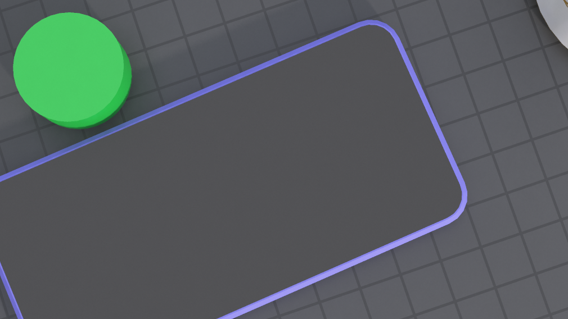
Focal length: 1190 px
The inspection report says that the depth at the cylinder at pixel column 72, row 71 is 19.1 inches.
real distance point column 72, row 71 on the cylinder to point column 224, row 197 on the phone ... 3.2 inches
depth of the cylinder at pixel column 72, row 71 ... 19.1 inches
